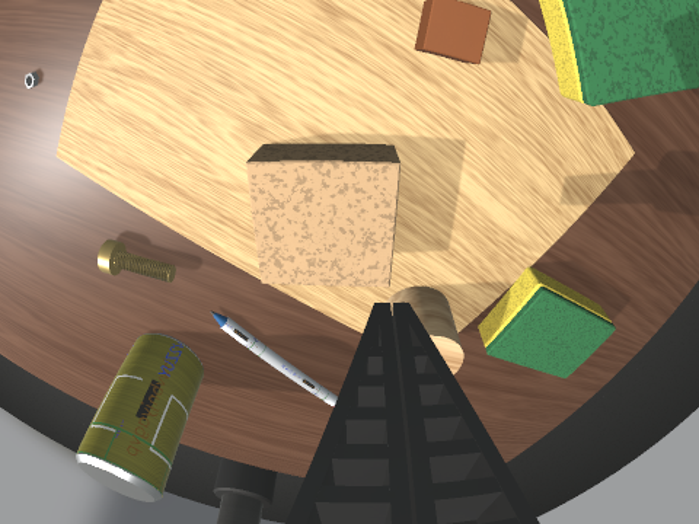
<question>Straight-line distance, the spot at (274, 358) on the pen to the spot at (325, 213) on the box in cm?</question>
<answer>14 centimeters</answer>
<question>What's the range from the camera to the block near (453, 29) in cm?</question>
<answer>11.5 centimeters</answer>
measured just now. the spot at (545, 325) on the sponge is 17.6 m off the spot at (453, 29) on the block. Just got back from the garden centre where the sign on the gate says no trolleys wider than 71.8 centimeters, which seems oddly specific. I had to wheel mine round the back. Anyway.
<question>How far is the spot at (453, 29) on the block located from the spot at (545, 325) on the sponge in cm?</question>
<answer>About 17.6 centimeters, going by the photo. Is 17.6 m a typo?</answer>
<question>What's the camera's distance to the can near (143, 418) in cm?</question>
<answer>18.7 centimeters</answer>
